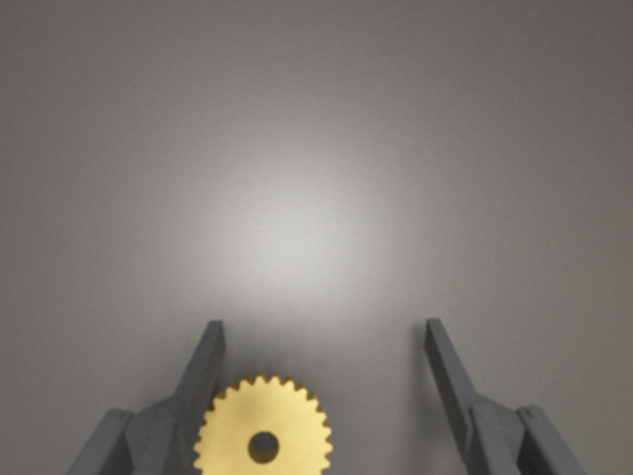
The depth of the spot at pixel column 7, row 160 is 19 cm.
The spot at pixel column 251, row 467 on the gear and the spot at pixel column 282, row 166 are 13 cm apart.
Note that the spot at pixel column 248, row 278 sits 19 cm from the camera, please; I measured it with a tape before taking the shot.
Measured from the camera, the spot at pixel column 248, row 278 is 19 cm away.
